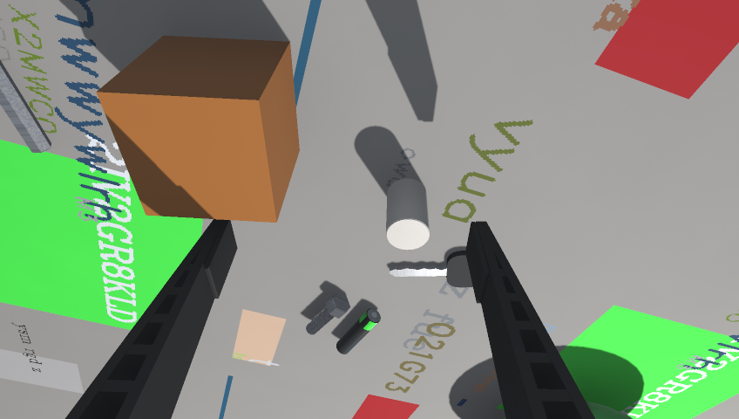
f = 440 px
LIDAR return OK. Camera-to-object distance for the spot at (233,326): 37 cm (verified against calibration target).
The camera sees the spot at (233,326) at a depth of 37 cm.
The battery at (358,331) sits 34.5 cm from the camera.
